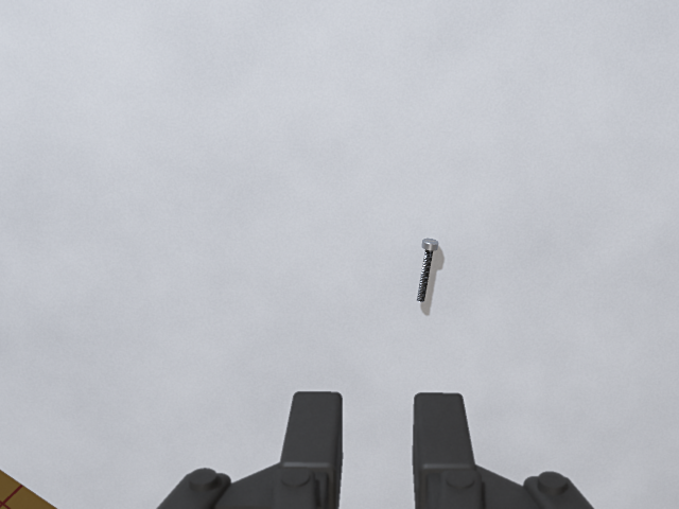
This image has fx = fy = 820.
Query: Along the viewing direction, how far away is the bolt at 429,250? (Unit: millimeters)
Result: 283
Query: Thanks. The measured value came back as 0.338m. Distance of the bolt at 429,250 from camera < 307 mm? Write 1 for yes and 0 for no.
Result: 0
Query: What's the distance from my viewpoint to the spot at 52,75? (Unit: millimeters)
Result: 326
